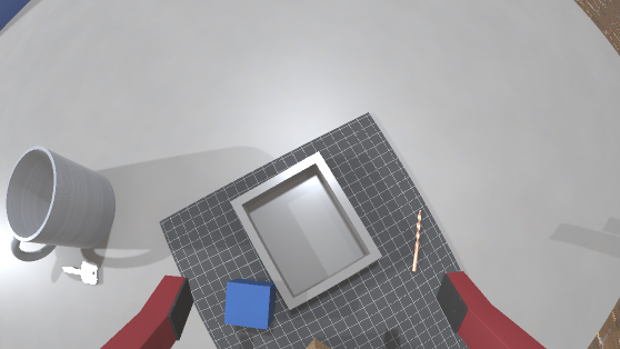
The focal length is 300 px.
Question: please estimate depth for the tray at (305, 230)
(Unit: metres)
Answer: 0.238 m

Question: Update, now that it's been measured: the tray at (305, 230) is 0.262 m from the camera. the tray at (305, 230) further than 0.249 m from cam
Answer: yes

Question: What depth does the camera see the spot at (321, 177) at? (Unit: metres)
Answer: 0.27 m

